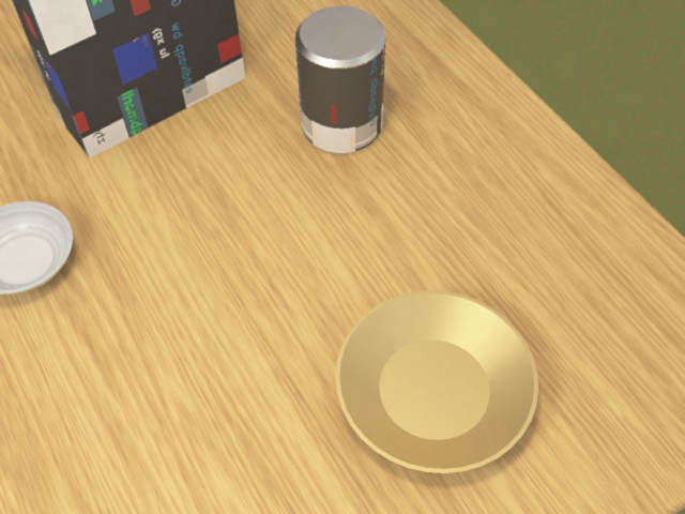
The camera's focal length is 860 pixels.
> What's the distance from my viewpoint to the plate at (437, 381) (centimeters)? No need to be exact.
63 cm
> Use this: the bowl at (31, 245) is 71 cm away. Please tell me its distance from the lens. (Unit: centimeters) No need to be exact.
71 cm
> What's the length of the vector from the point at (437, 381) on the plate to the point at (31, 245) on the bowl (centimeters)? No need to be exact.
35 cm
